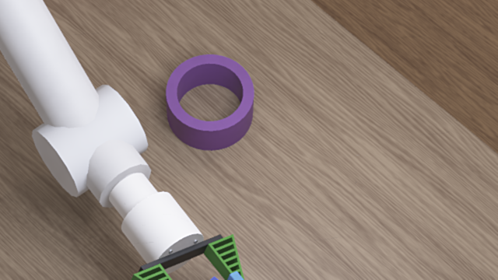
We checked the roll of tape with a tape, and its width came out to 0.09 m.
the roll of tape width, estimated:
0.09 m
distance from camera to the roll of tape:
1.85 m
